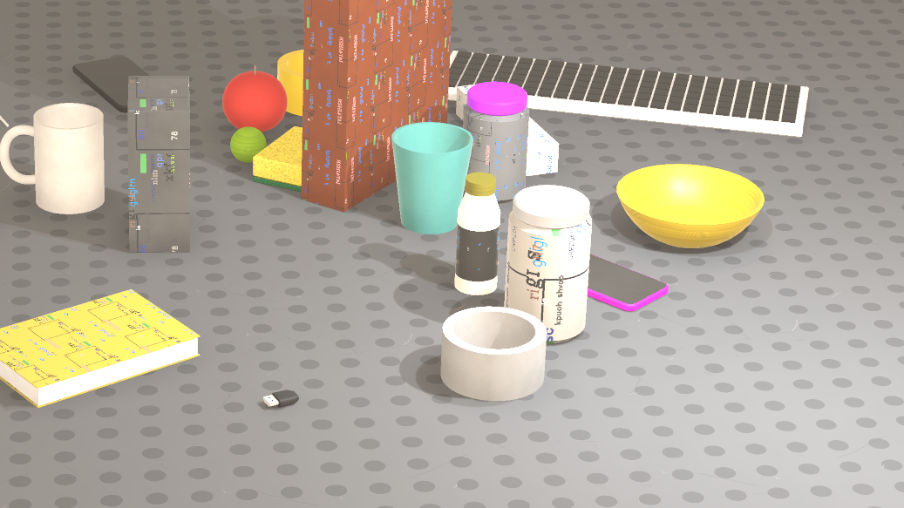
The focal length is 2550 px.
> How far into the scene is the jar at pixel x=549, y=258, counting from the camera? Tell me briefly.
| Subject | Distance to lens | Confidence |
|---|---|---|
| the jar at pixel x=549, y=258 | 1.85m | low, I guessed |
Close to 2.4m.
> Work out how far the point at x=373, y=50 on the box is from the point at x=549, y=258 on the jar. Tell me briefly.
~0.38m
